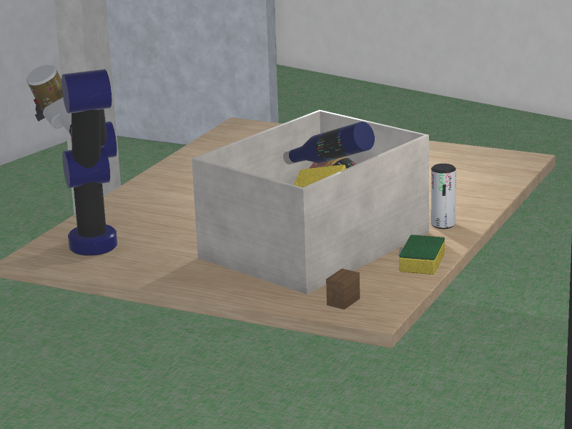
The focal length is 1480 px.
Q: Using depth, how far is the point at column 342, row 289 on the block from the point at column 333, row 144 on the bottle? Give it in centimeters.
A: 36
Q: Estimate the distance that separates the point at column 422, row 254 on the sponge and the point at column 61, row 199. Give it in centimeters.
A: 286
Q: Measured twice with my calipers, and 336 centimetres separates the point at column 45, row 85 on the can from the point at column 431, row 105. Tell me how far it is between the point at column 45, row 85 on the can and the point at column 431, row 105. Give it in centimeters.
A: 336
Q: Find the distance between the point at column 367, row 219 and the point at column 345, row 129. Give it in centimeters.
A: 19
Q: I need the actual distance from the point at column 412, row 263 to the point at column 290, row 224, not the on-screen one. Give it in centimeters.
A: 27
